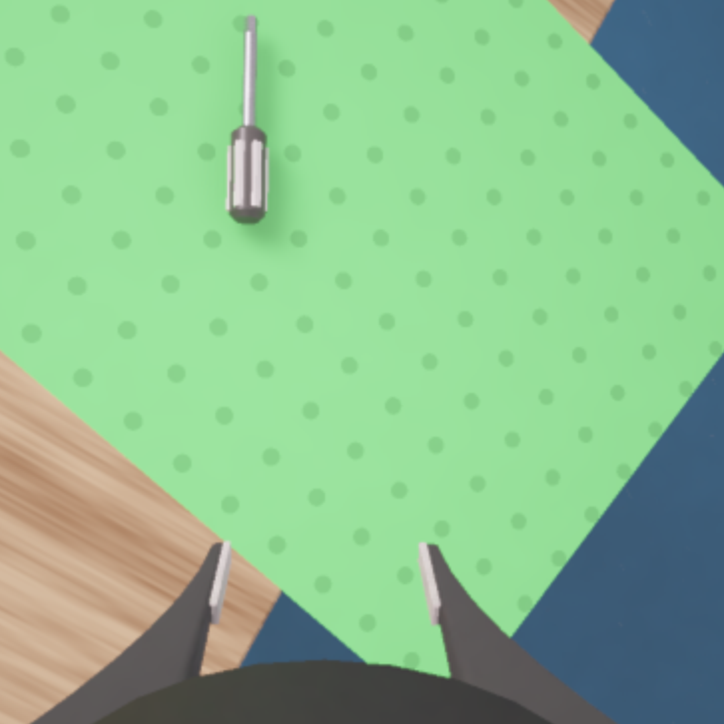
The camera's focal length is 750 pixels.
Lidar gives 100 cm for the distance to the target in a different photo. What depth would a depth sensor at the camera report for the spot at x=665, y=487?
About 126.9 cm
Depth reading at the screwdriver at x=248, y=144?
About 40.8 cm
